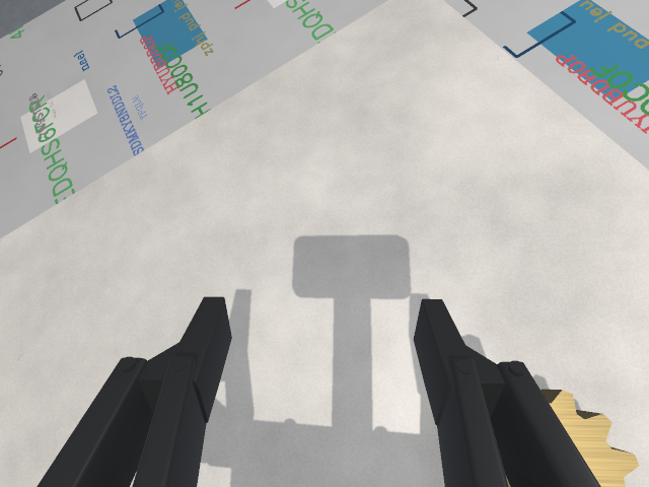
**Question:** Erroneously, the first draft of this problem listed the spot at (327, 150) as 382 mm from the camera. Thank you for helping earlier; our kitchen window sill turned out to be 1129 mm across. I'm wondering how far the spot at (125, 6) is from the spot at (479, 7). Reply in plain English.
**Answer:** 248 mm or so.

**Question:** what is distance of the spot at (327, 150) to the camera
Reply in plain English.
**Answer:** Approximately 198 mm.

